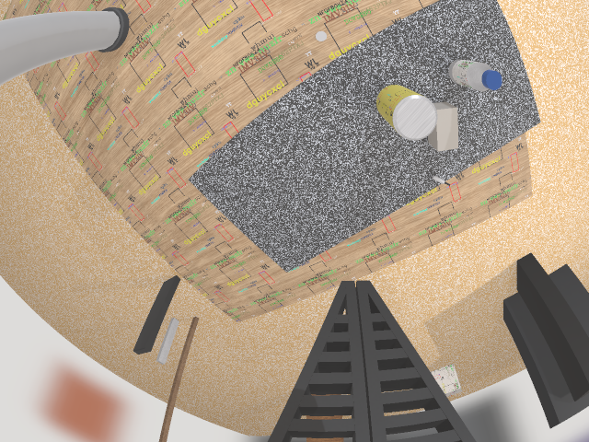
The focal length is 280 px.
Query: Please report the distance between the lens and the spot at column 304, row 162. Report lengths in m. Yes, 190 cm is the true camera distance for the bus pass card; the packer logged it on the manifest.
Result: 0.507 m
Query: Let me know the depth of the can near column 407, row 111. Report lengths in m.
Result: 0.323 m
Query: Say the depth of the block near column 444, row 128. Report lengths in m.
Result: 0.395 m
